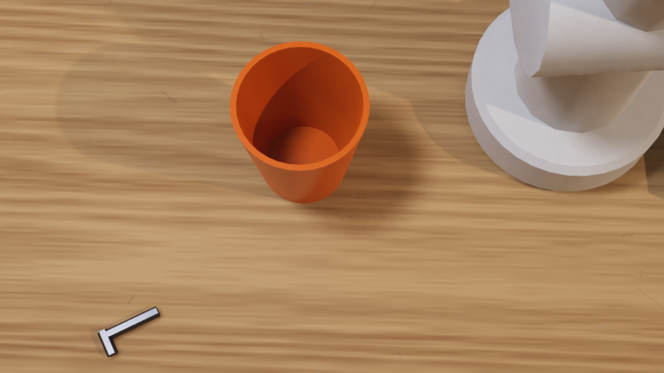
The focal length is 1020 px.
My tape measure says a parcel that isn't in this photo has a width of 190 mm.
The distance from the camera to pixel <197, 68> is 592 mm.
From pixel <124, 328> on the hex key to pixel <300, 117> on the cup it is 149 mm.
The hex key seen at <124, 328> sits 539 mm from the camera.
